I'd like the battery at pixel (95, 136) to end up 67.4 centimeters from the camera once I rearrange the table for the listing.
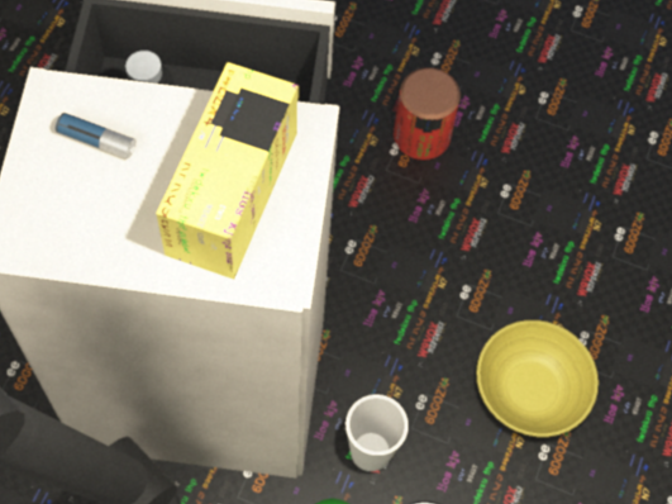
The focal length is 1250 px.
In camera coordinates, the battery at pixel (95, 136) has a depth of 101.3 centimeters.
